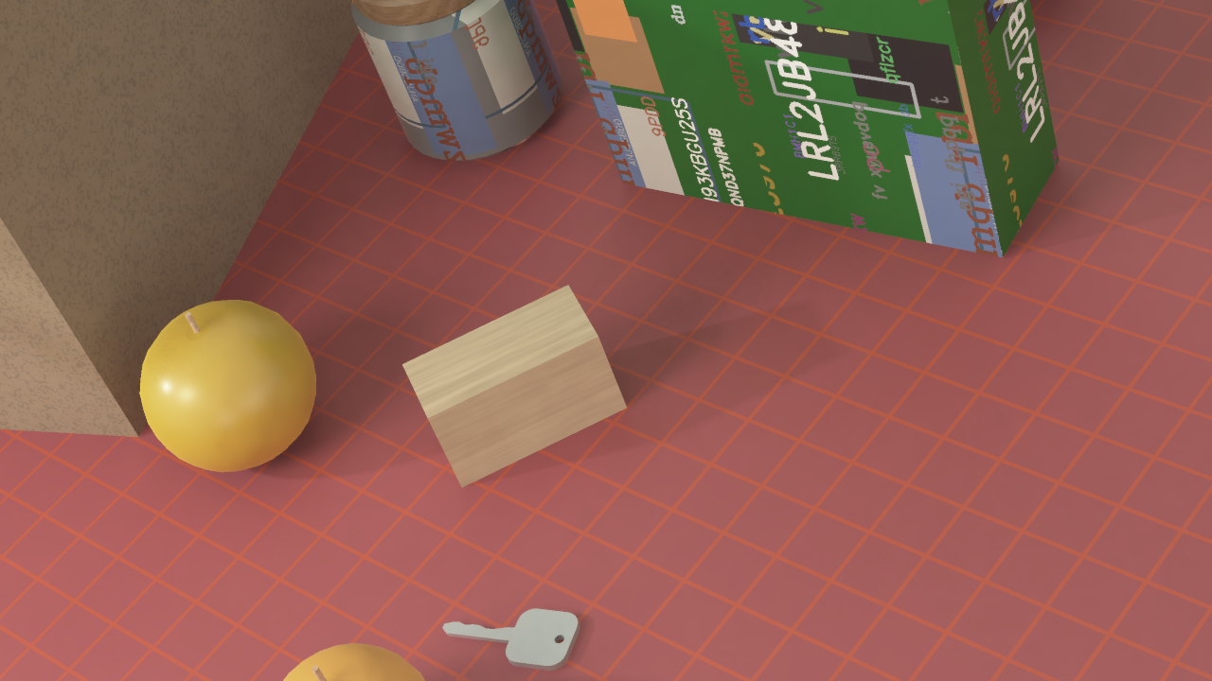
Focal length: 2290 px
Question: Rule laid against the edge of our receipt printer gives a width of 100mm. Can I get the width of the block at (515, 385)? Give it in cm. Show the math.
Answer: Distance from the camera ~ 93.1 cm
Opposite edges: (432, 425), (601, 344)
Apparent span = sqrt((601 - 432)**2 + (425 - 344)**2) = 187 px
Real span = distance from the camera * apparent span / focal length = 93.1 * 187 / 2290 = 7.6 cm
